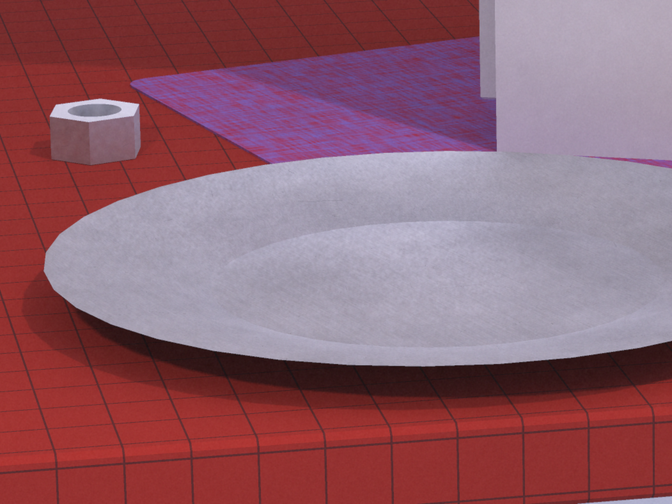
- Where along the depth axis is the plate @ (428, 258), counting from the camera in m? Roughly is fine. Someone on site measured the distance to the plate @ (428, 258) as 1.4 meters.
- That's given as 1.4 meters.
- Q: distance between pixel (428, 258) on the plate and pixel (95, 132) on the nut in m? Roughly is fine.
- 0.2 meters
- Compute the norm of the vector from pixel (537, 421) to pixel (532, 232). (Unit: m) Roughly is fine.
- Straight line: 0.2 meters.
